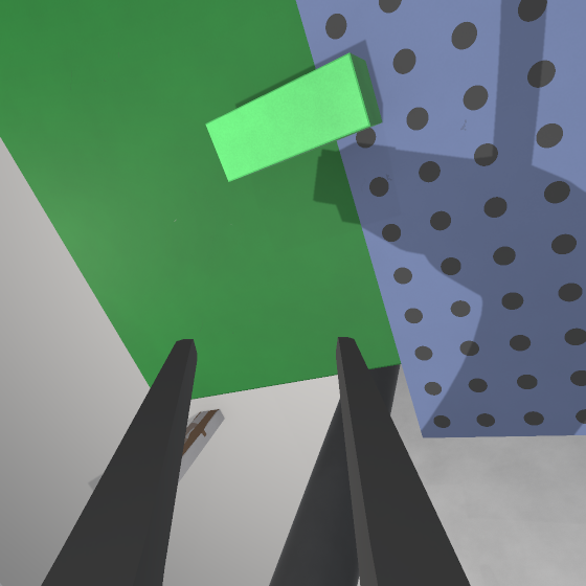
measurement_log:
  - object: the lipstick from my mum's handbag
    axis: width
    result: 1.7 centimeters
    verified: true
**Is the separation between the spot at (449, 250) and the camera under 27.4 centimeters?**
yep

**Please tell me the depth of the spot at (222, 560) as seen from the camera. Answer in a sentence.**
That's 212.2 centimeters.

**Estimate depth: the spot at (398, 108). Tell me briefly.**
About 19.2 centimeters.

